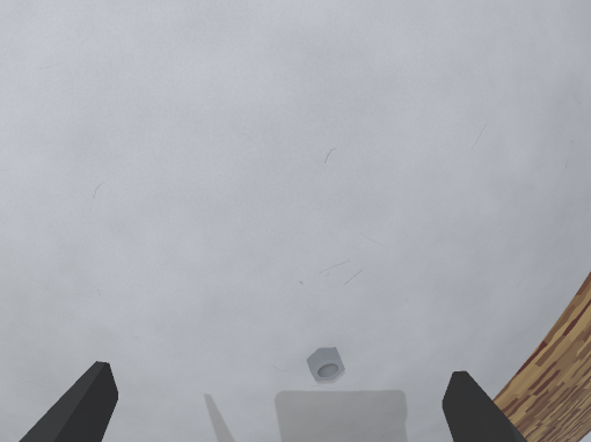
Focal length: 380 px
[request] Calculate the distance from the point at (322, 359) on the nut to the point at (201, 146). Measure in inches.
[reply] roughly 4.4 inches
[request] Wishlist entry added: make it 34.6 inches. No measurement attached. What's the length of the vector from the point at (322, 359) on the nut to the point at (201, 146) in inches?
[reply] roughly 4.4 inches
